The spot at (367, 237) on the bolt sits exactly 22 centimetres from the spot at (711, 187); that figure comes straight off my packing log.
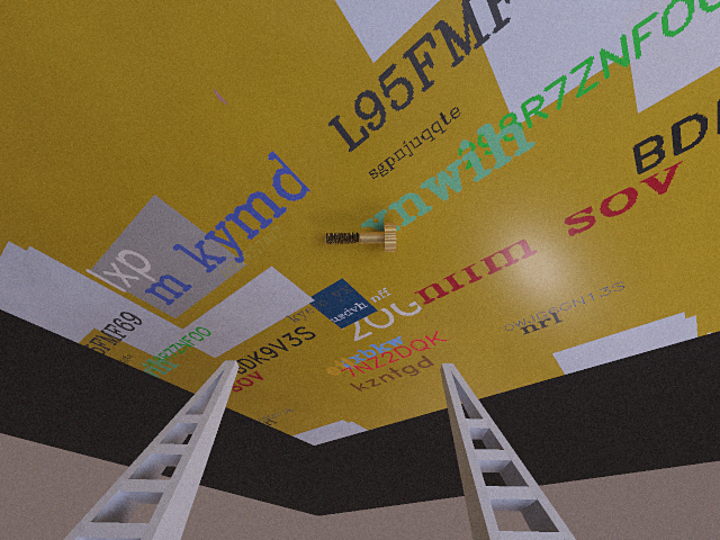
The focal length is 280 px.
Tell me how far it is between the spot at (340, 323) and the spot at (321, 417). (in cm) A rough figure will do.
22

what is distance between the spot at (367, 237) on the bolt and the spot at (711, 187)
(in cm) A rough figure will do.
22

